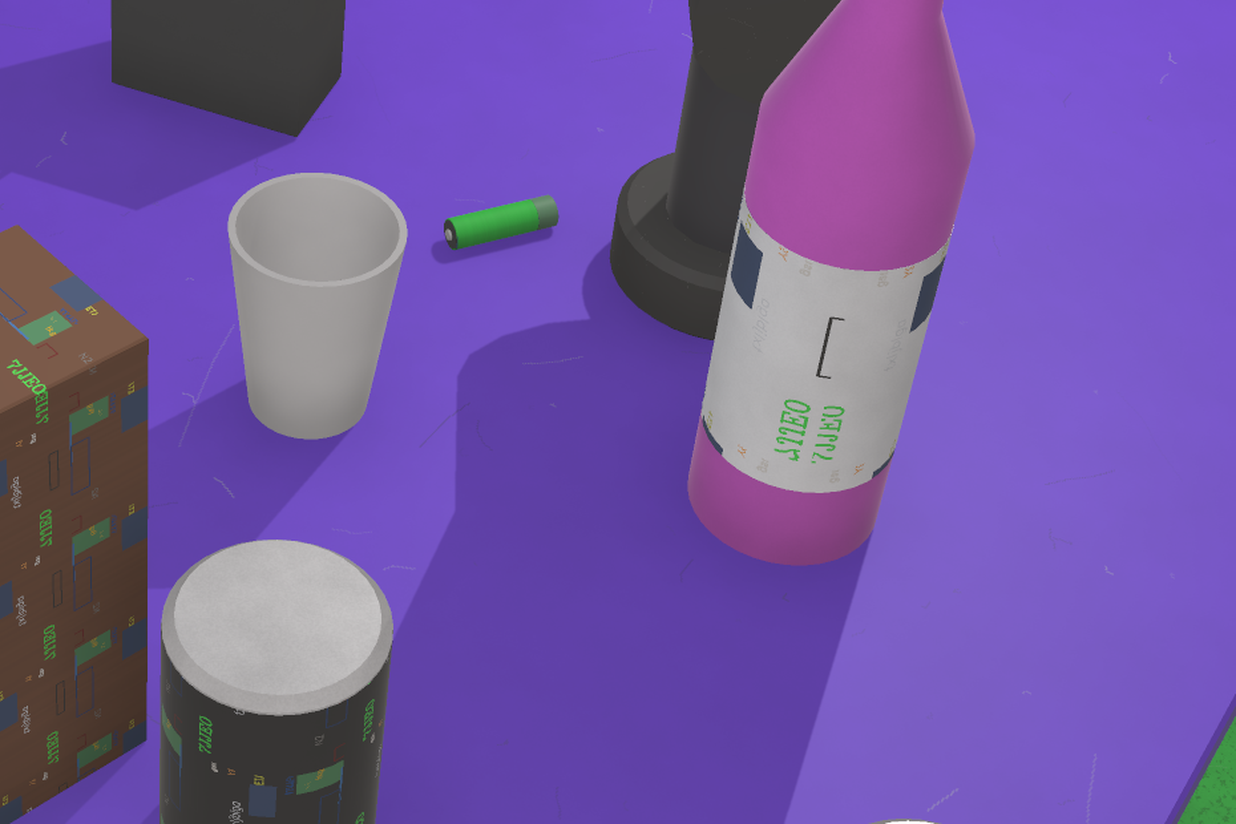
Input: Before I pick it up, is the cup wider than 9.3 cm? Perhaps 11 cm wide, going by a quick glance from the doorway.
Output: No.
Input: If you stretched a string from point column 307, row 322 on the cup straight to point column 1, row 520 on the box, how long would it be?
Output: I get 22.3 cm.
